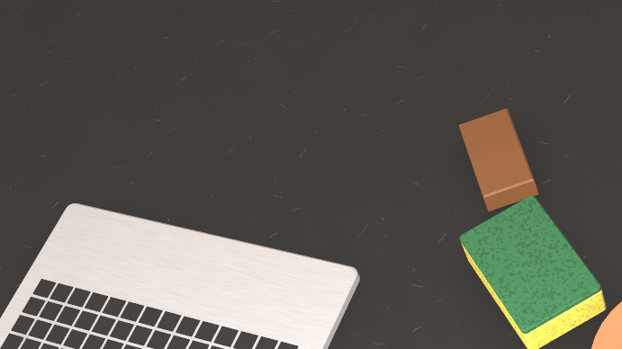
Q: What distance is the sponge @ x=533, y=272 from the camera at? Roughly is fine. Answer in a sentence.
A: The range from the camera to the sponge @ x=533, y=272 is 113cm.
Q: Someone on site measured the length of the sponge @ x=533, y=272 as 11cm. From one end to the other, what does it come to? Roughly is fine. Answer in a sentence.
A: Along its longest axis, the sponge @ x=533, y=272 measures 11cm.
